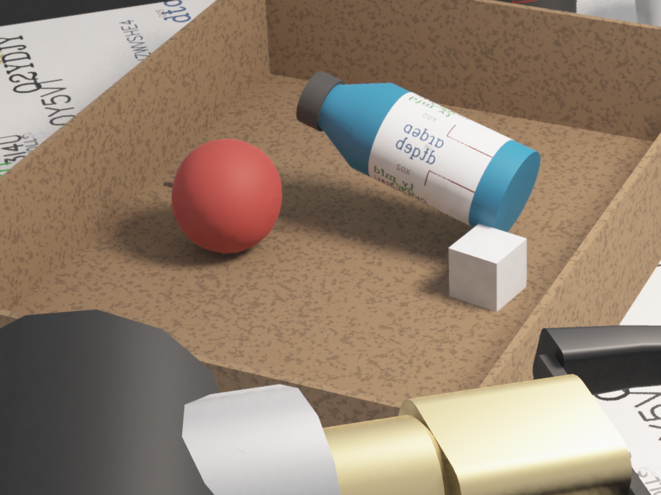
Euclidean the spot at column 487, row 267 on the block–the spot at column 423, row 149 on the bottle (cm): 7.5
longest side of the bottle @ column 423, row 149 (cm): 13.4
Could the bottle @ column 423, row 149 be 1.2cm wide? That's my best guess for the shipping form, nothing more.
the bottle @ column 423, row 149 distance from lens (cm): 110.3
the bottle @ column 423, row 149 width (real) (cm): 5
